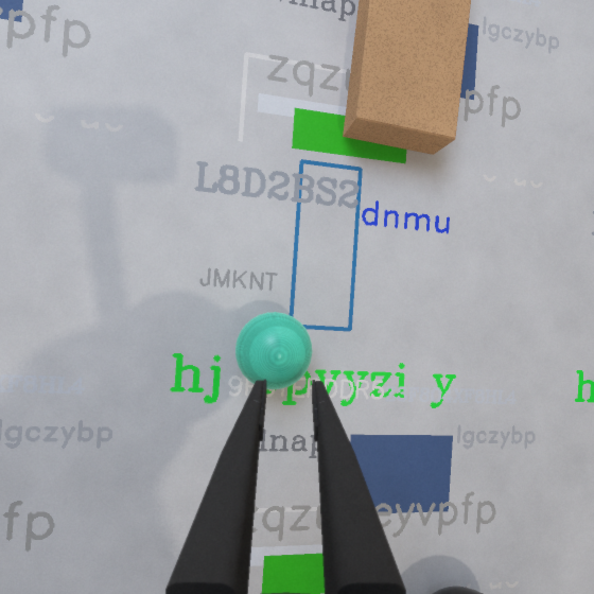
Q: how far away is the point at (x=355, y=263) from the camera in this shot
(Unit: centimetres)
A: Around 25.3cm.
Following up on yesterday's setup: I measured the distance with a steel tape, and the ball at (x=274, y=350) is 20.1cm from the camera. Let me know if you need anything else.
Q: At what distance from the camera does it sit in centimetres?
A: 20.1cm.
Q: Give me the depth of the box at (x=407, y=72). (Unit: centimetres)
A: Around 23cm.
